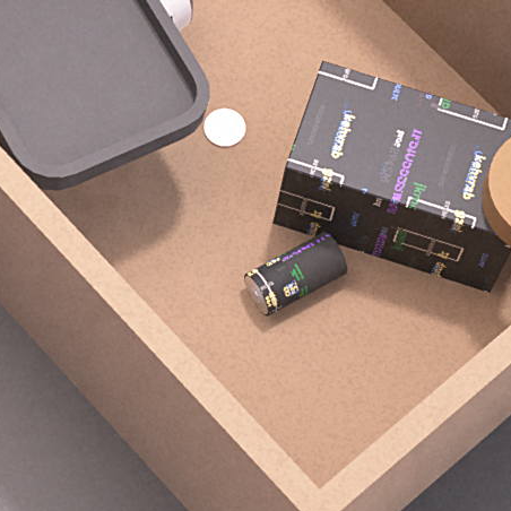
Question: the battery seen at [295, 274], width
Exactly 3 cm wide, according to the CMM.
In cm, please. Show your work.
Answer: Actual size ≈ 3.0 cm (given)
Answer: 3.0 cm
